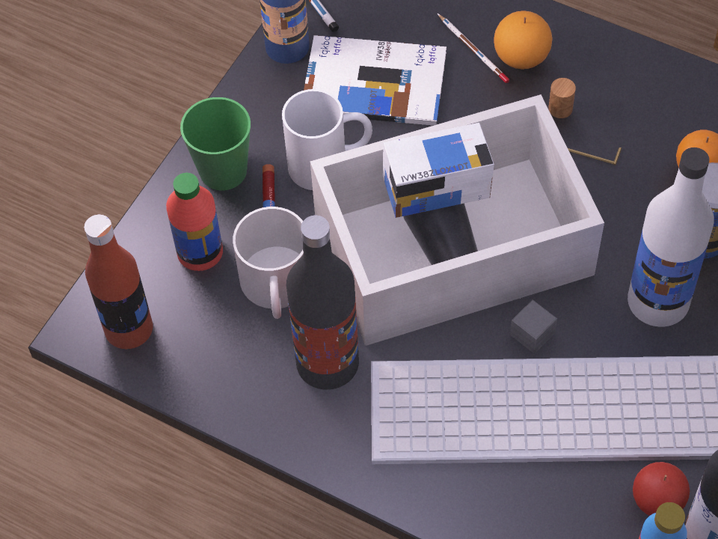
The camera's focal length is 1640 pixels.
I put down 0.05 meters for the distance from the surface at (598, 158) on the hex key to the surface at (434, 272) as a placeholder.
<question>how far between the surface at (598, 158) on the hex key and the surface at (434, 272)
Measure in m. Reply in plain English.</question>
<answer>0.34 meters</answer>
